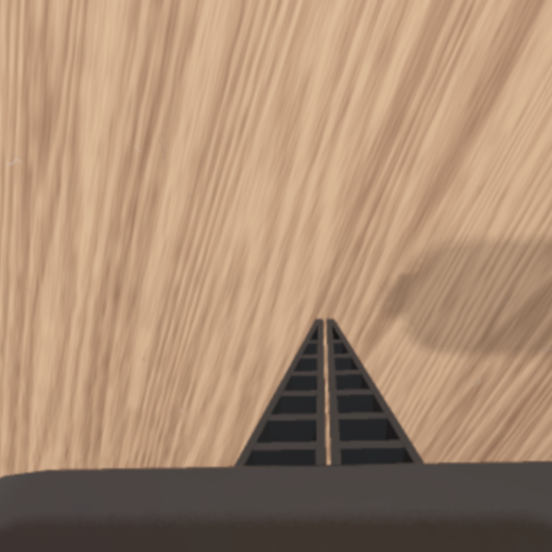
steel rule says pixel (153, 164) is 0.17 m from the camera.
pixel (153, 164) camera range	0.17 m
